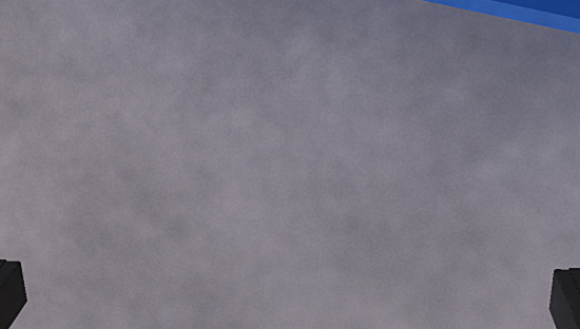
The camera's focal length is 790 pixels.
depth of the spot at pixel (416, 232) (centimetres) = 28.7
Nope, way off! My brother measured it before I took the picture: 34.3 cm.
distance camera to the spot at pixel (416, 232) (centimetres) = 34.3
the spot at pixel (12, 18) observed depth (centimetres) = 32.7
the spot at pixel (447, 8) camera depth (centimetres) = 30.2
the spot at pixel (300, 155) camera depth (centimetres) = 33.5
